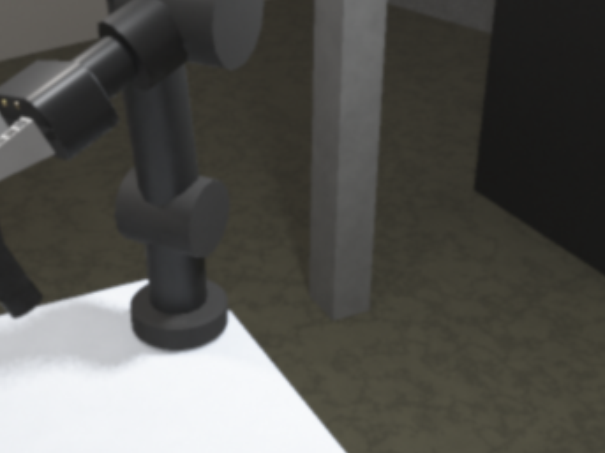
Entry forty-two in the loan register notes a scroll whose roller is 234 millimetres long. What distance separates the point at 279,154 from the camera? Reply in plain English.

The scene depth at the point at 279,154 is 3222 millimetres.

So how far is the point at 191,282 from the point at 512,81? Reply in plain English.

The distance from the point at 191,282 to the point at 512,81 is 1883 millimetres.

